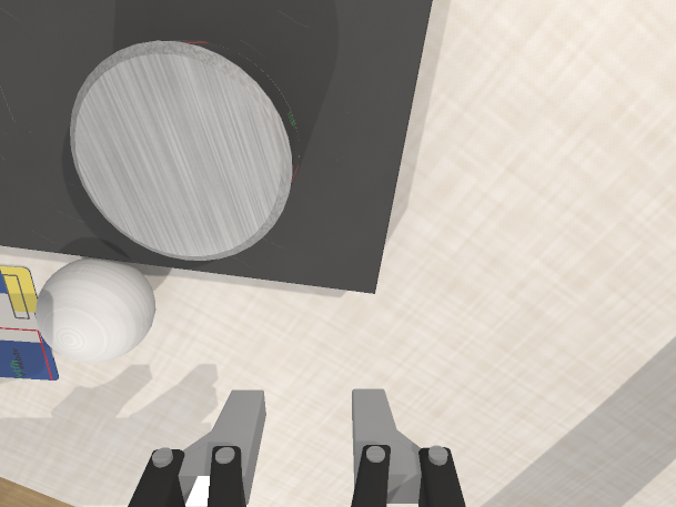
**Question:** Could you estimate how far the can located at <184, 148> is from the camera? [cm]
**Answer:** 16.9 centimeters

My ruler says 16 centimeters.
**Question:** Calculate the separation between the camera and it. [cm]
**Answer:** 16 centimeters

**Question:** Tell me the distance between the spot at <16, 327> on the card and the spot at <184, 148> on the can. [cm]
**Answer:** 19.6 centimeters

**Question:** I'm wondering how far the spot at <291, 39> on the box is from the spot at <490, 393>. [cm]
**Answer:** 23.4 centimeters

